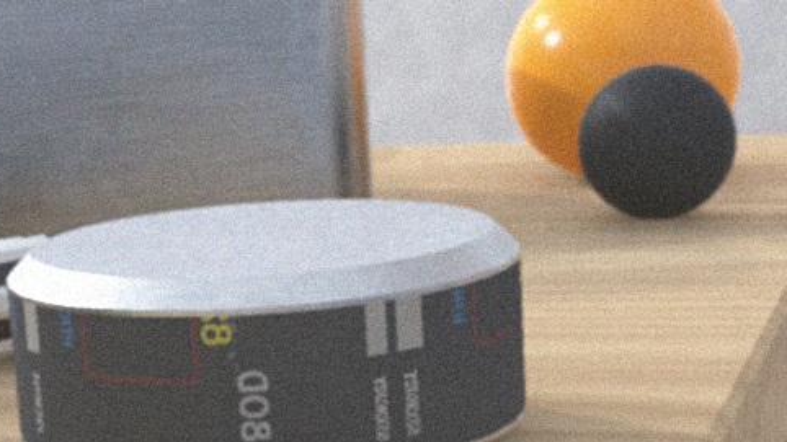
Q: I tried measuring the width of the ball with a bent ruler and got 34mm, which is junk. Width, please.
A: 38mm
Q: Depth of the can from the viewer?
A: 316mm
